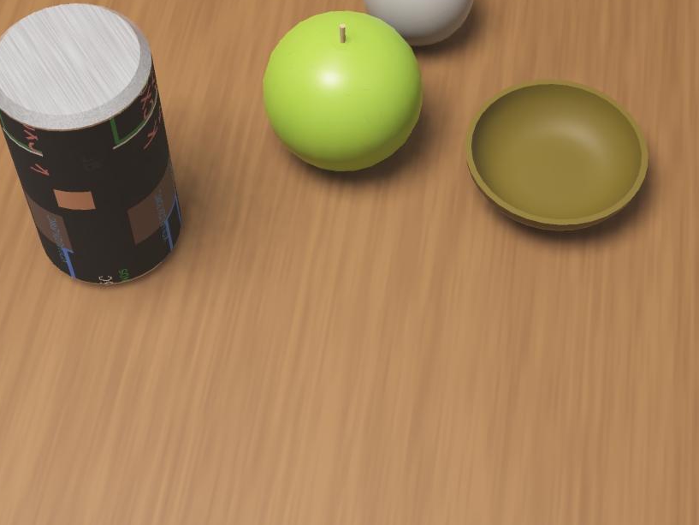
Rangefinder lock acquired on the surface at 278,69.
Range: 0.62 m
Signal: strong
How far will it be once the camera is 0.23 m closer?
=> That would be 0.39 m.
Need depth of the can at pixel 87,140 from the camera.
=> The can at pixel 87,140 is at a depth of 0.532 m.
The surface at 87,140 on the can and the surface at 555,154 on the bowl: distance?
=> Measured point to point, the surface at 87,140 on the can and the surface at 555,154 on the bowl are 0.242 m apart.
